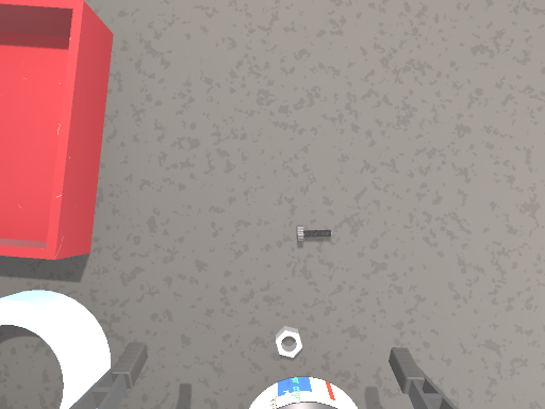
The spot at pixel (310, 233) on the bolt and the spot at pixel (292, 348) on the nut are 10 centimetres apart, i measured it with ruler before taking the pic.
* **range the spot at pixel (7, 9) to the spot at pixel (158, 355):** 31.4 centimetres.
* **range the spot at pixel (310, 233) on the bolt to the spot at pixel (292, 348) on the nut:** 10 centimetres.
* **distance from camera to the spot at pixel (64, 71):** 25.9 centimetres.
